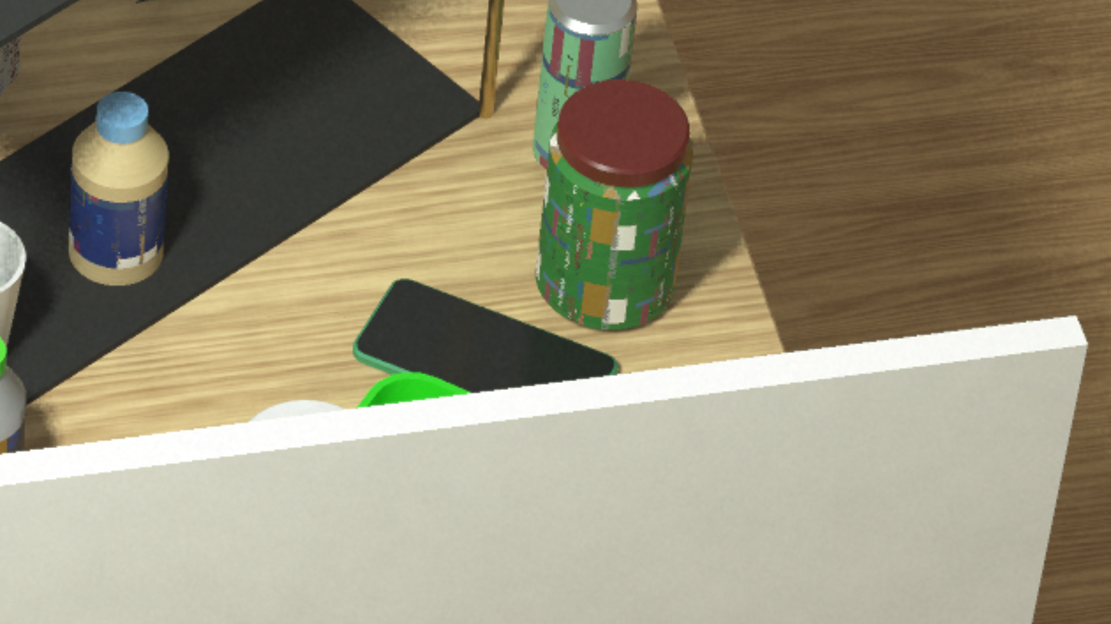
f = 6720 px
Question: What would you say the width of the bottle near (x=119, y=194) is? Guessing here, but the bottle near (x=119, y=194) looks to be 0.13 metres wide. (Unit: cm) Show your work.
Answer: Depth ≈ 395.2 cm
Endpoints: (70, 186), (164, 190)
Size in the image = √((164 - 70)² + (190 - 186)²) = 94 px
True size = depth × size in the image / focal length = 395.2 × 94 / 6720 = 5.5 cm
